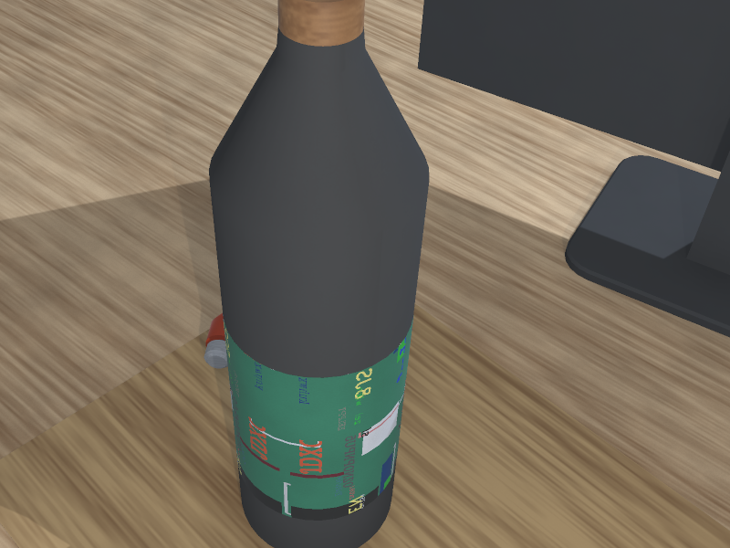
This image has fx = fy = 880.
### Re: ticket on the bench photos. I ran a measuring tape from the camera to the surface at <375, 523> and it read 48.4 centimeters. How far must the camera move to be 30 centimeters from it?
18.4 centimeters

